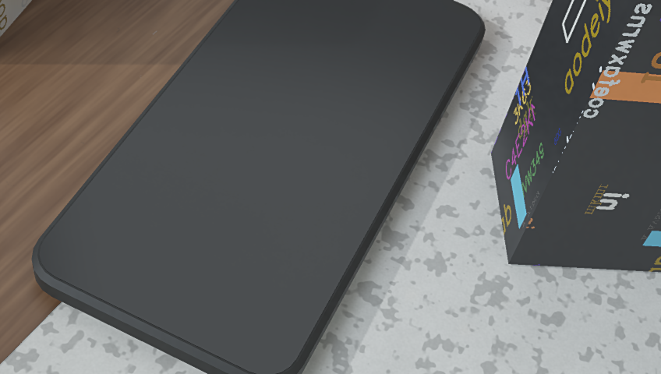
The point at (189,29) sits 318mm from the camera.
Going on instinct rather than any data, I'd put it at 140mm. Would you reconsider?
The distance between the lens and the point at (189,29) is 318mm.
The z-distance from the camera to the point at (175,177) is 272mm.
